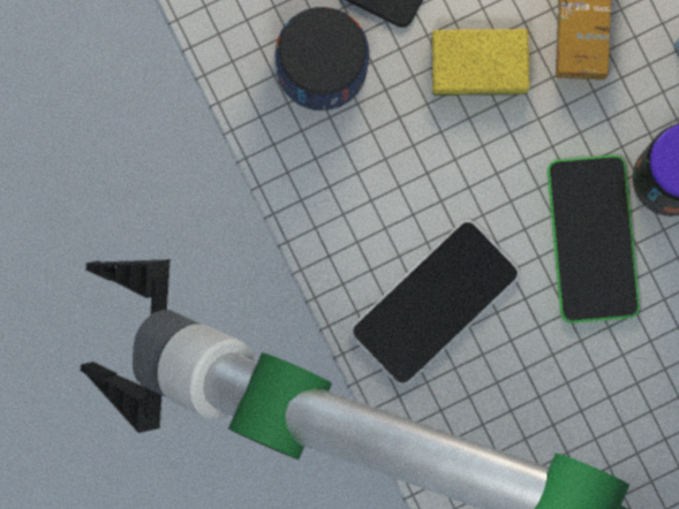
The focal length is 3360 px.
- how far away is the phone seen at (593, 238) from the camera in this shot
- Around 3.06 m.
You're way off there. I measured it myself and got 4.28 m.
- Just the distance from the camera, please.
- 4.28 m.
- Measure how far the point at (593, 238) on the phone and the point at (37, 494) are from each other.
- Around 1.49 m.
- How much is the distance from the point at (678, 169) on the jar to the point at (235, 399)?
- Around 0.66 m.
